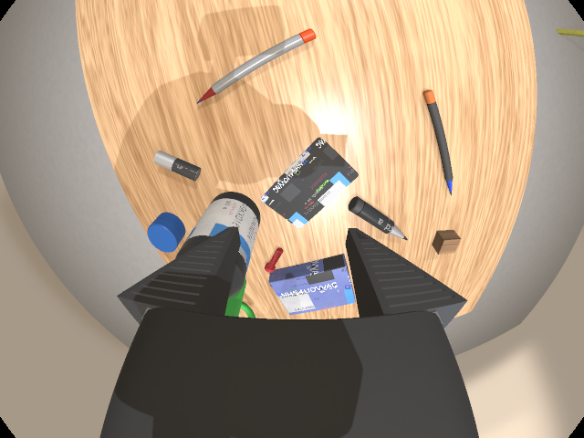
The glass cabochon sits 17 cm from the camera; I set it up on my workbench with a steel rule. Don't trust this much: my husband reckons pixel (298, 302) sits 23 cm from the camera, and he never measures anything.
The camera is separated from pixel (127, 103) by 16.1 cm.
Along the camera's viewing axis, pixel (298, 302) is 27.5 cm out.
